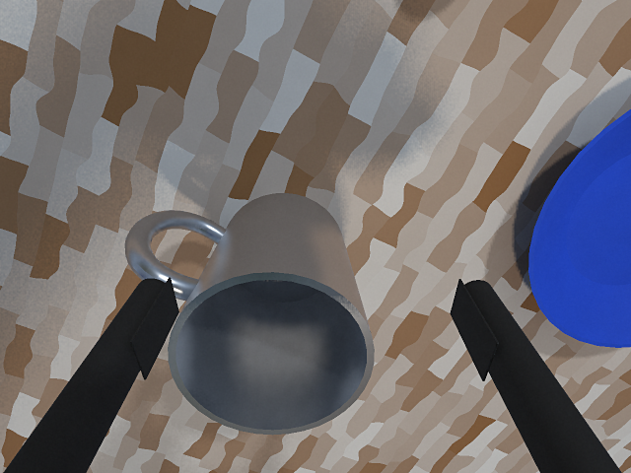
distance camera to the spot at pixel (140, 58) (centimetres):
18
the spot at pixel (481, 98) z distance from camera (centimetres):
20
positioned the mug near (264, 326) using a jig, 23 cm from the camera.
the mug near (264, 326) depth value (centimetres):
23
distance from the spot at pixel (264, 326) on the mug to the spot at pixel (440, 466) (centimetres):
26
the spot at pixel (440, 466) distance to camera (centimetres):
35
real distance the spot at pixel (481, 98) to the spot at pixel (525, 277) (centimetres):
14
